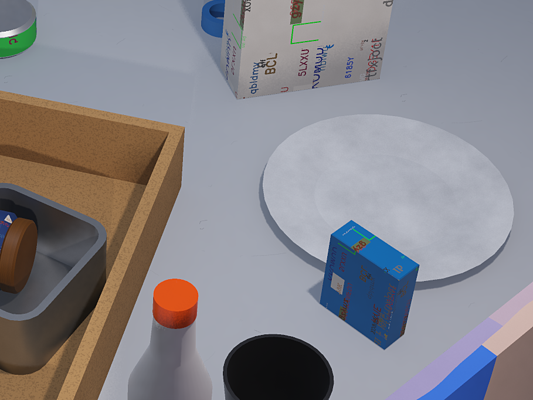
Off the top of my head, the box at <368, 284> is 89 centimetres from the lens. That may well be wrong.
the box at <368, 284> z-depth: 117 centimetres
